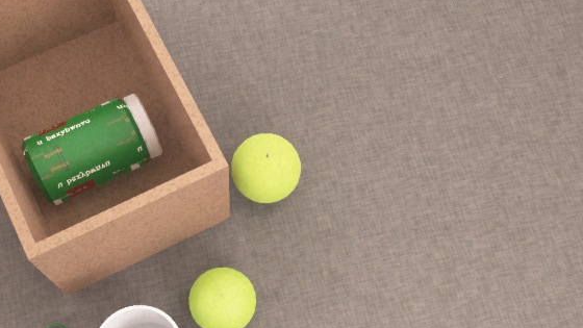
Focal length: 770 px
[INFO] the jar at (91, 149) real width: 78 mm
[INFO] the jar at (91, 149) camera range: 820 mm
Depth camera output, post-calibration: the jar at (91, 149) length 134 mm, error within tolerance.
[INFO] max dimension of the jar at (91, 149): 134 mm
